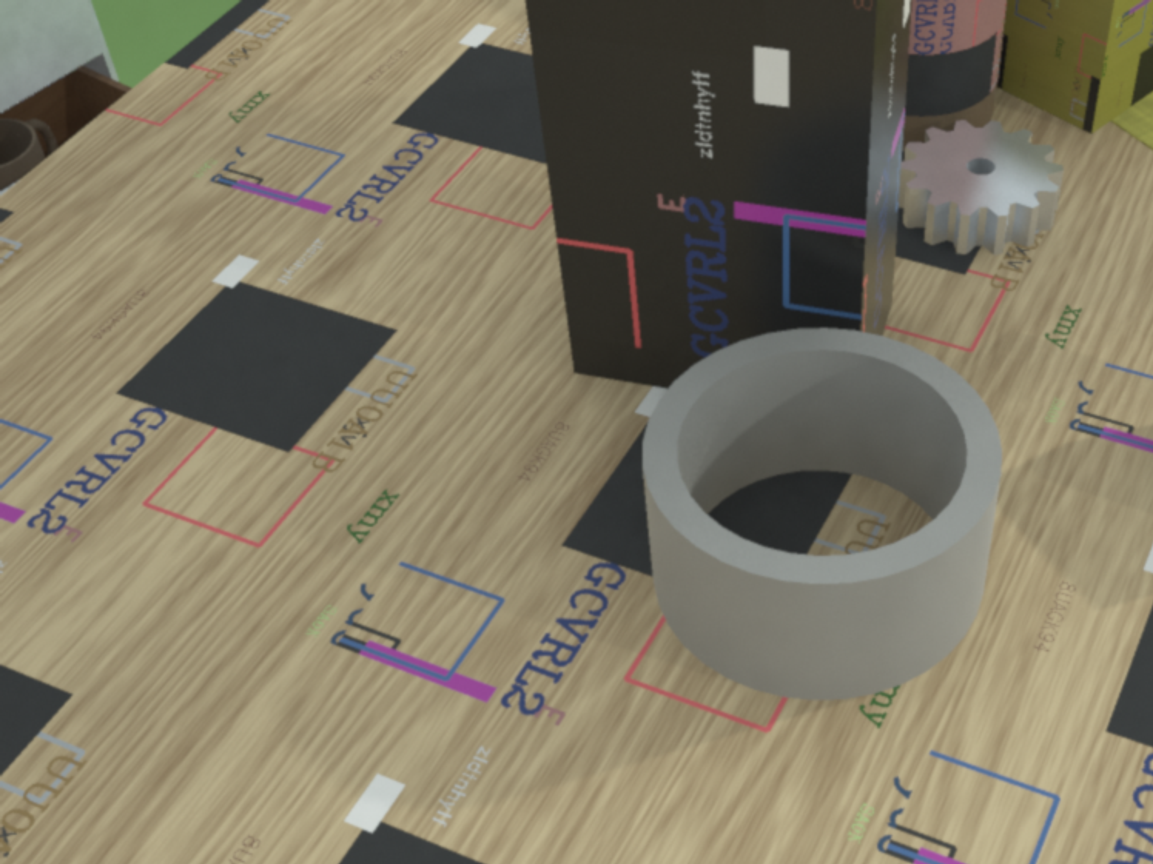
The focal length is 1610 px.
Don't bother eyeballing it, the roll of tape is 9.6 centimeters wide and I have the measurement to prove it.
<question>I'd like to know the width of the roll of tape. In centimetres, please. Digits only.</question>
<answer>9.6</answer>
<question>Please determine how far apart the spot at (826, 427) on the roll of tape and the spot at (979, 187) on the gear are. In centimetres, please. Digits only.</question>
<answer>14.2</answer>
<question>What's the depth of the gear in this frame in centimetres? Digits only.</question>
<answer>59.9</answer>
